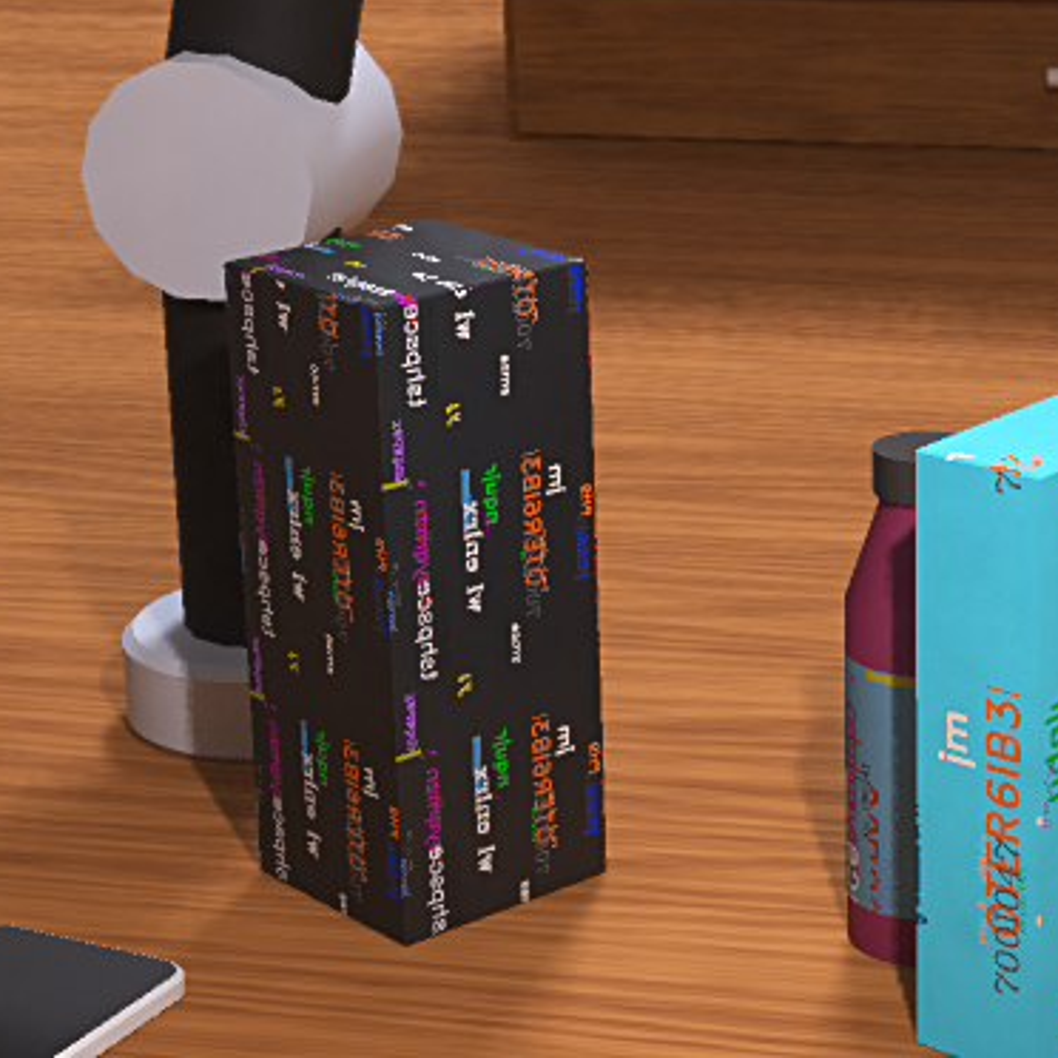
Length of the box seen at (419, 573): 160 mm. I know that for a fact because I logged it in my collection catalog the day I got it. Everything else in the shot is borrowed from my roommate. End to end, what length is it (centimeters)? 16 centimetres
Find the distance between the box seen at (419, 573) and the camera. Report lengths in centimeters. 75.2 centimetres
